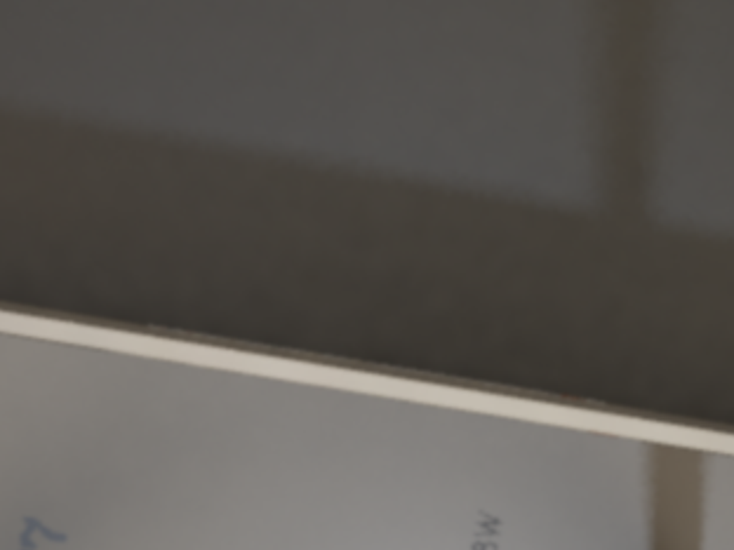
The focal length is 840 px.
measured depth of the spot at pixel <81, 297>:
128 millimetres
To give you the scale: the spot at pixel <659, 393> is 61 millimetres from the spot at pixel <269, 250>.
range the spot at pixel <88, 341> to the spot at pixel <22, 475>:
19 millimetres
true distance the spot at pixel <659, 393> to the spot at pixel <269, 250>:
61 millimetres
